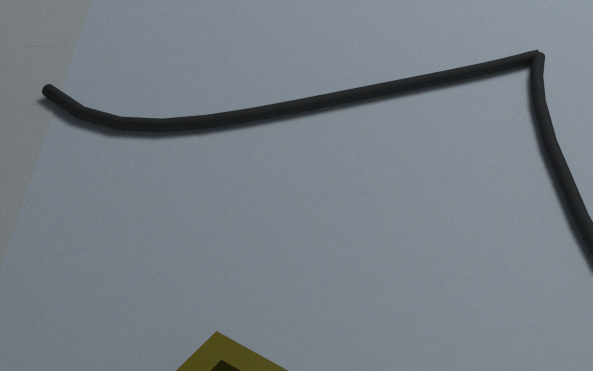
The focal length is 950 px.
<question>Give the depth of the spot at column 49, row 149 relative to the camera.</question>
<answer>Approximately 328 millimeters.</answer>
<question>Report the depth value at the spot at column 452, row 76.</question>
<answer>Approximately 366 millimeters.</answer>
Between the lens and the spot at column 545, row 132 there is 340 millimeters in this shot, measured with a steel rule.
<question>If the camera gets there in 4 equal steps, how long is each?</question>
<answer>85 millimeters.</answer>
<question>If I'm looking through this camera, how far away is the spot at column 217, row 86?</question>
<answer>Approximately 366 millimeters.</answer>
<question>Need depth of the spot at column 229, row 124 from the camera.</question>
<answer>Approximately 343 millimeters.</answer>
